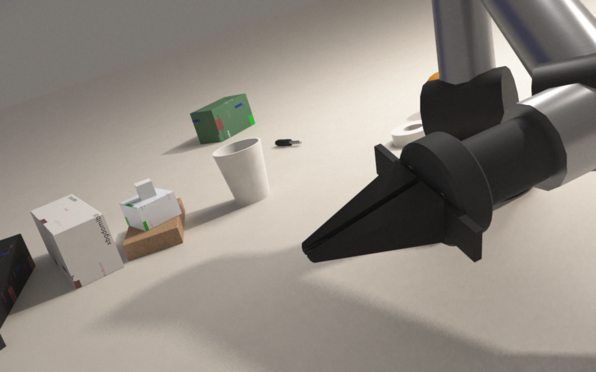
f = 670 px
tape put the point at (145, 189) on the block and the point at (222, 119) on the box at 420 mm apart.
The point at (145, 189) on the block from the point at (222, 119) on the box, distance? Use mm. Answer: 420 mm
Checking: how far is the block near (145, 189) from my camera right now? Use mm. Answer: approx. 714 mm
